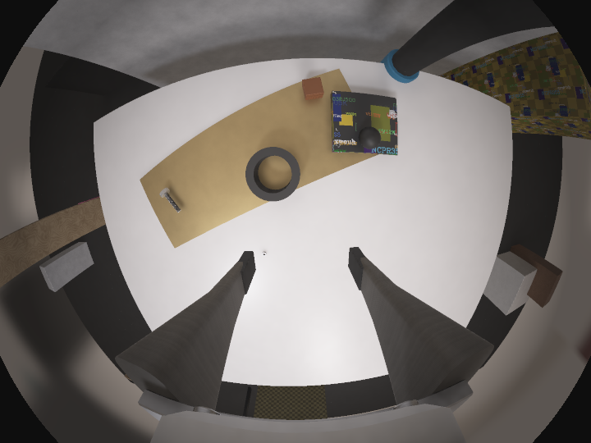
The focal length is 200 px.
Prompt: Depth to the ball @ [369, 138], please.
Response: Approximately 0.341 metres.

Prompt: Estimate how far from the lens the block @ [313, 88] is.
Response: It's 0.342 metres away.

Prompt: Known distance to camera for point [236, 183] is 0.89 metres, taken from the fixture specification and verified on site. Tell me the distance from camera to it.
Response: That's 0.89 metres.

